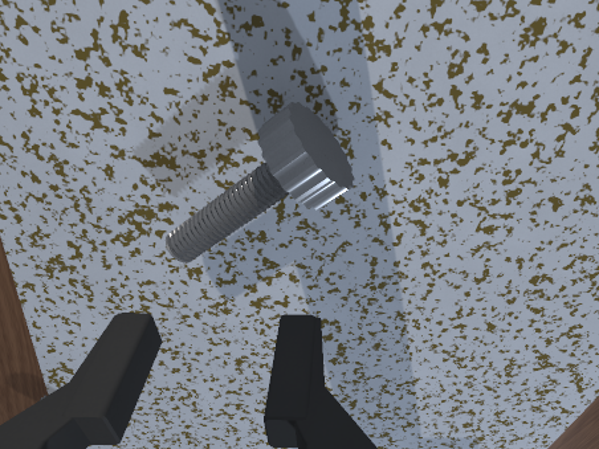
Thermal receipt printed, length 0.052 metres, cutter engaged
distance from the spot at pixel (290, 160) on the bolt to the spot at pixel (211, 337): 0.153 metres
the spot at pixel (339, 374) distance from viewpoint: 0.277 metres
